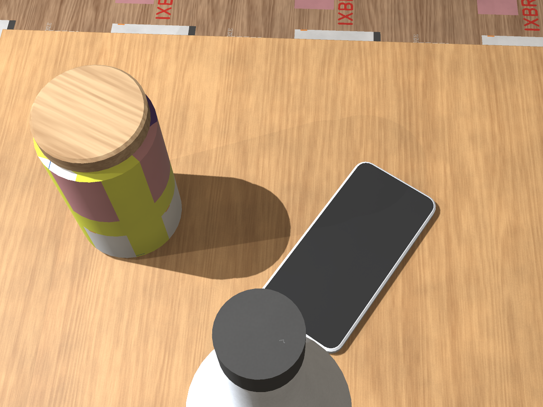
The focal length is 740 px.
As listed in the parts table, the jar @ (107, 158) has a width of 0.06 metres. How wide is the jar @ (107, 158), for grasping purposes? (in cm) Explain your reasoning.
Actual span ≈ 6.0 cm, as given
So the width is 6.0 cm.
